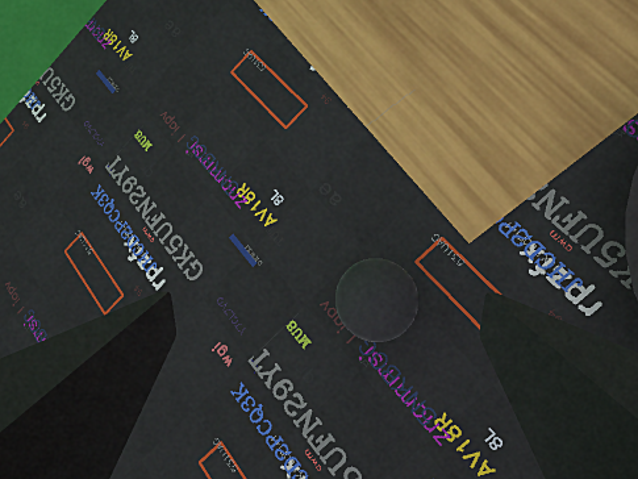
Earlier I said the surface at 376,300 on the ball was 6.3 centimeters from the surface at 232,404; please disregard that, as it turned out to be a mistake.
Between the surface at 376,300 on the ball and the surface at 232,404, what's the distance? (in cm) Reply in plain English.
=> About 11.5 centimeters, straight-line.
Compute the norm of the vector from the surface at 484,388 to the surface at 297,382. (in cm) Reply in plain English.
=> It comes to 9.6 centimeters.
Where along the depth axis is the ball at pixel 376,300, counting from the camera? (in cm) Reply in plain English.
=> Somewhere near 17.2 centimeters.
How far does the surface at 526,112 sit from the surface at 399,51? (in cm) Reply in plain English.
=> It's about 7.7 centimeters.
